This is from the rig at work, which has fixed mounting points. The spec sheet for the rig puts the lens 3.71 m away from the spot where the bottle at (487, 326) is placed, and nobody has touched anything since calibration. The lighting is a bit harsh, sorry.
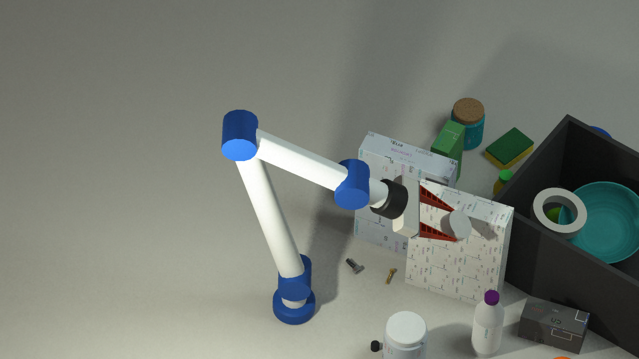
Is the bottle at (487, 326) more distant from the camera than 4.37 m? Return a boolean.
False
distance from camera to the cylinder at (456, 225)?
3.64 m.
